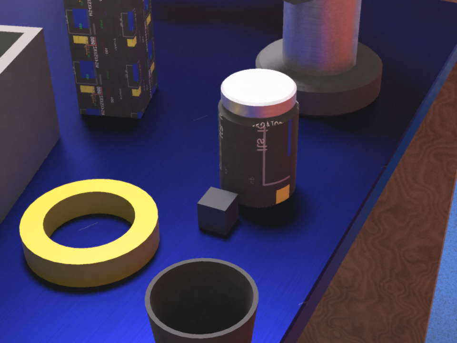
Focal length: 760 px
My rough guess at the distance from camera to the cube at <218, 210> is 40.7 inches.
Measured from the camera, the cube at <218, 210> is 24.9 inches away.
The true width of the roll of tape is 4.3 inches.
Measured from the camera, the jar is 24.6 inches away.
